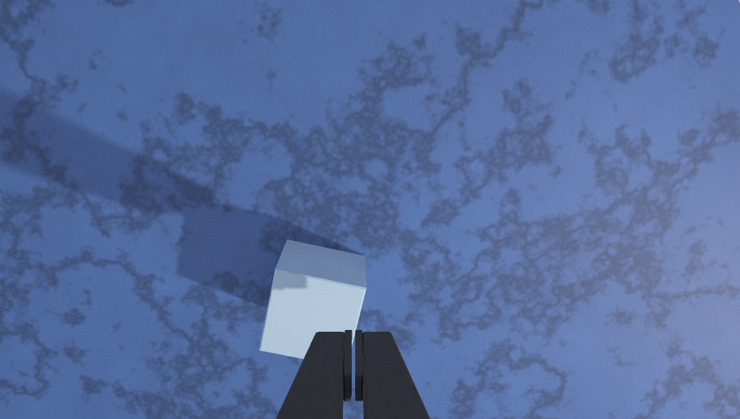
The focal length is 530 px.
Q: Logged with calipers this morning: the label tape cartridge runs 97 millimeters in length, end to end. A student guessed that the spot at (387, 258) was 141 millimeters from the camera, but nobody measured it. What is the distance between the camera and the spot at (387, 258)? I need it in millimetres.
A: 178 millimeters
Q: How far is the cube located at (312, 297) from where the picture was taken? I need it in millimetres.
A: 152 millimeters
